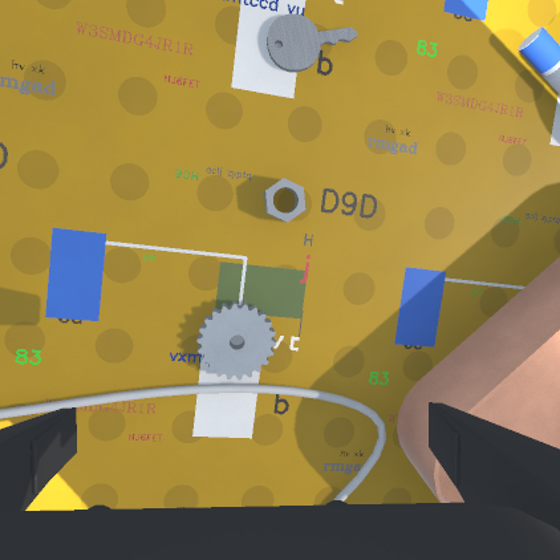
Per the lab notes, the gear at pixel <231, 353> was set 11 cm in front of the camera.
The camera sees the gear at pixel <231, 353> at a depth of 11 cm.
